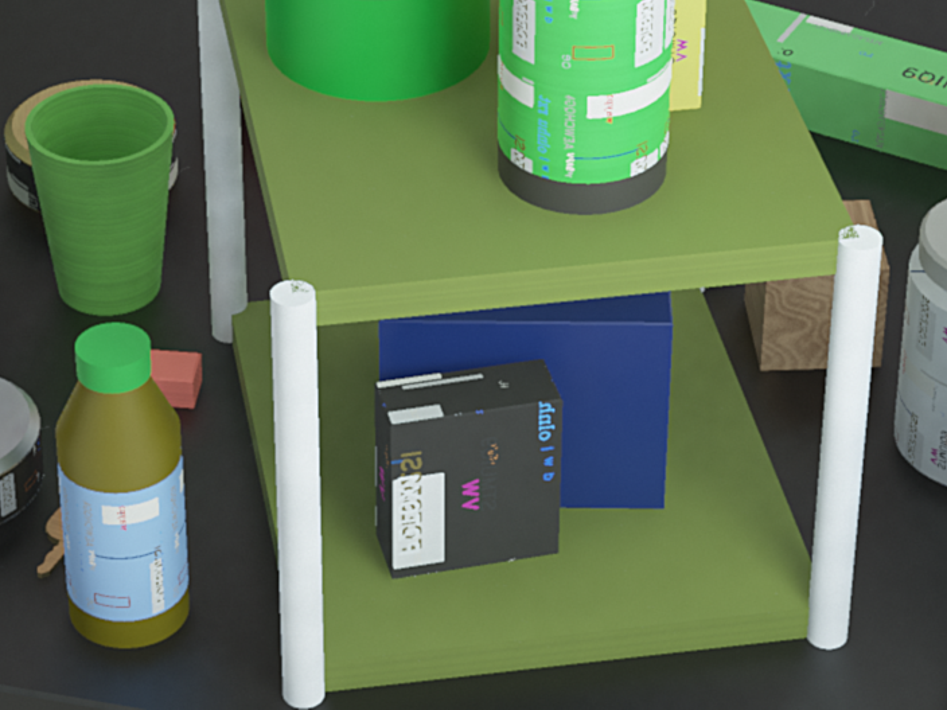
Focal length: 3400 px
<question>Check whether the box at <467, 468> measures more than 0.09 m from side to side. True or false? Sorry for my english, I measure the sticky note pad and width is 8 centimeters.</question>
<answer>false</answer>
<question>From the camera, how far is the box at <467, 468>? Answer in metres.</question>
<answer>1.4</answer>
